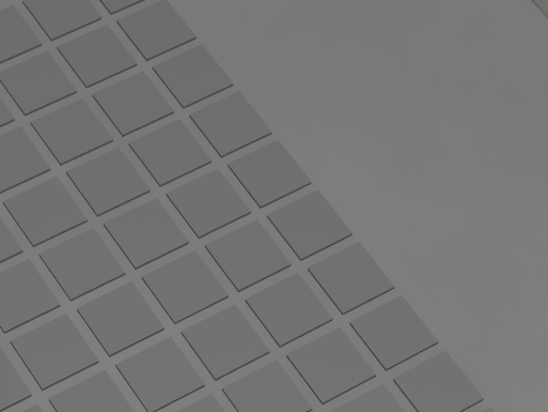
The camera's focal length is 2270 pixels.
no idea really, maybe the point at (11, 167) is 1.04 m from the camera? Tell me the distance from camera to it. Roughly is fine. 0.59 m.
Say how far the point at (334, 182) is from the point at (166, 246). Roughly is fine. 0.05 m.
